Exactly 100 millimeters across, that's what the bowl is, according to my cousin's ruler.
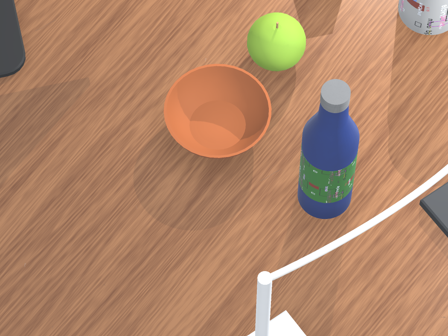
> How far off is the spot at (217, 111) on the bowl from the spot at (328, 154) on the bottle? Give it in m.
0.2 meters.
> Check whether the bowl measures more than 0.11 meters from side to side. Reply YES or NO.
NO.
